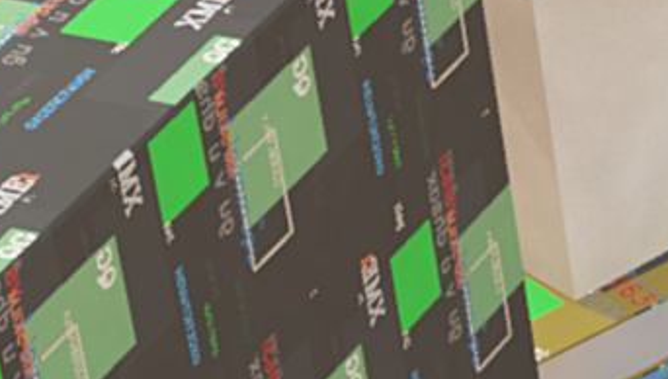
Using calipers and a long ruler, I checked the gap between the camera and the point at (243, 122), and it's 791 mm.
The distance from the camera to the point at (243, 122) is 791 mm.
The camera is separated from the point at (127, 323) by 771 mm.
